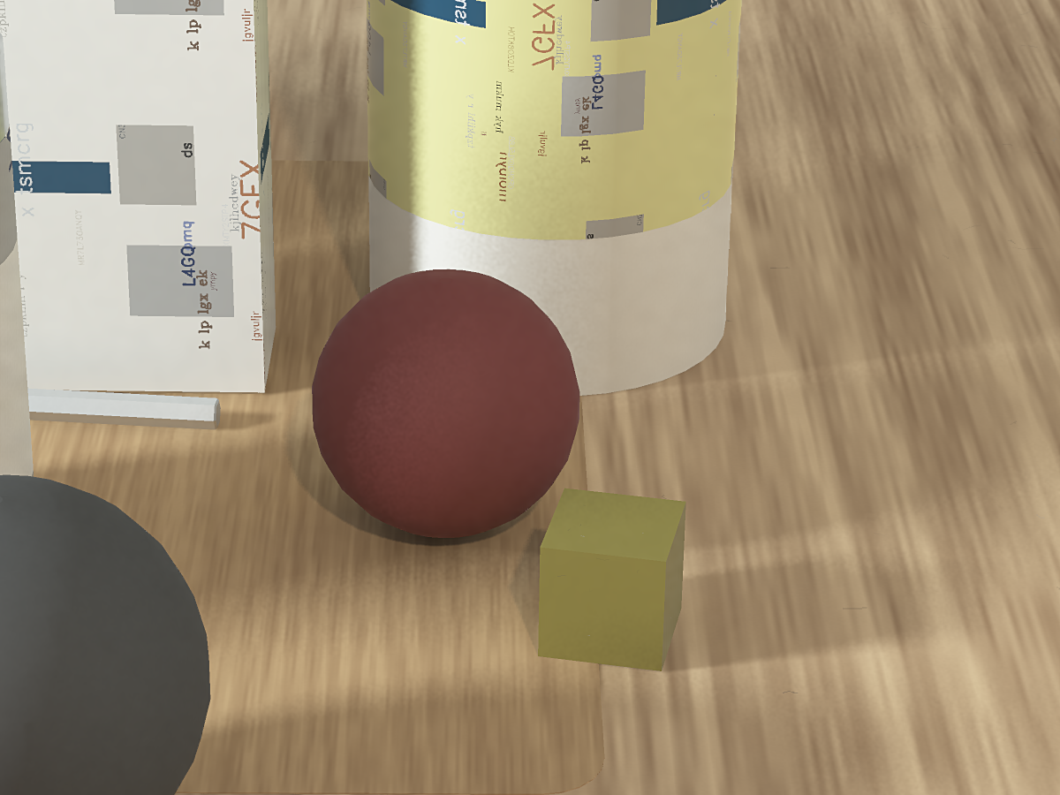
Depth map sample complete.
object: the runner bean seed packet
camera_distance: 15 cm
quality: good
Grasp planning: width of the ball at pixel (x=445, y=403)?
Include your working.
Depth ≈ 61.5 cm
Edge pixels: (351, 498), (540, 309)
Apparent size = √((540 − 351)² + (498 − 309)²) = 267 px
Focal length ≈ 2950 px
Real size = depth × apparent size / focal length = 61.5 × 267 / 2950 = 5.6 cm
